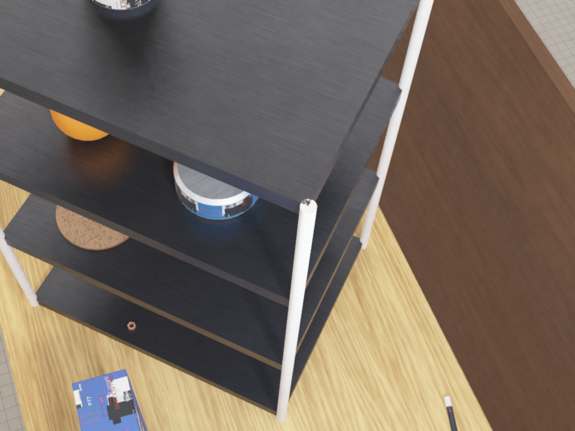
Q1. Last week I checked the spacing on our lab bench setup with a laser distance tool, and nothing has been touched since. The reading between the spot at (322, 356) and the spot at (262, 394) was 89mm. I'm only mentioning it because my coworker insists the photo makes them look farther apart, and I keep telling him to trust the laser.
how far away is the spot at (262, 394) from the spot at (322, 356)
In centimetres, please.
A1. 8.9 centimetres

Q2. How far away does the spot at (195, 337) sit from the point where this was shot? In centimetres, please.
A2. 100.2 centimetres

